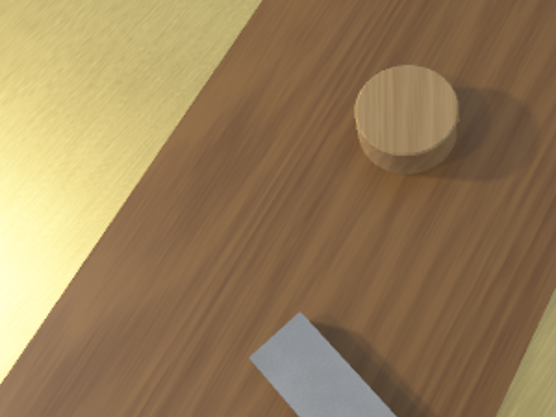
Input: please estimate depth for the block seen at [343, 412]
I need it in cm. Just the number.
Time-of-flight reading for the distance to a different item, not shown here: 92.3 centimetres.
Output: 29.2
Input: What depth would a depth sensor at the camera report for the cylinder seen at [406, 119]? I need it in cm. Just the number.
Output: 33.4
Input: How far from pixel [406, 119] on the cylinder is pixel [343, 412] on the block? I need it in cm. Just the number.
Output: 14.2
